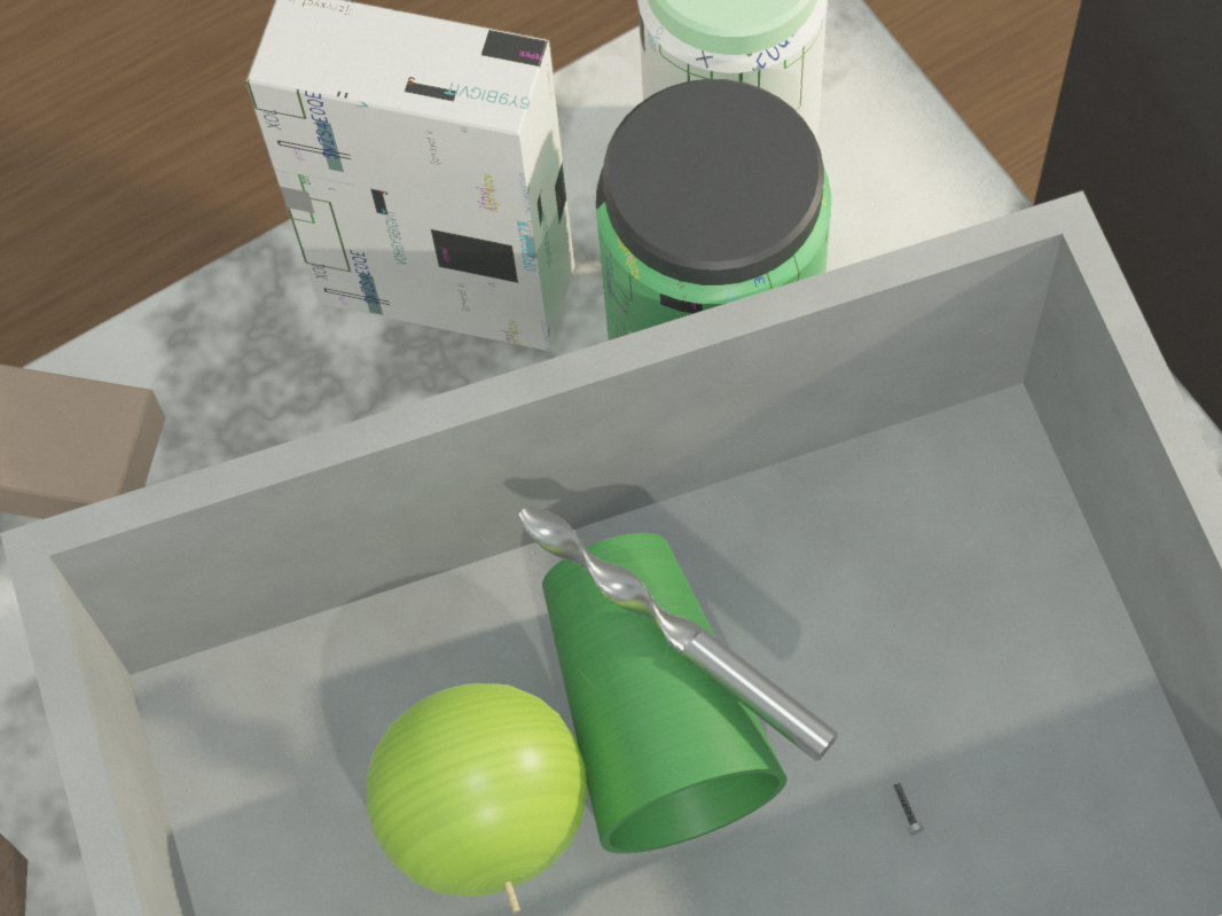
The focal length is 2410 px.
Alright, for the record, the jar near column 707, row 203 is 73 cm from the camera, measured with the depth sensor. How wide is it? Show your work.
Depth = 73.0 cm (given)
Edge pixels: (597, 226), (821, 156)
Size in the image = sqrt((821 - 597)**2 + (226 - 156)**2) = 235 px
True size = depth * size in the image / focal length = 73.0 * 235 / 2410 = 7.1 cm
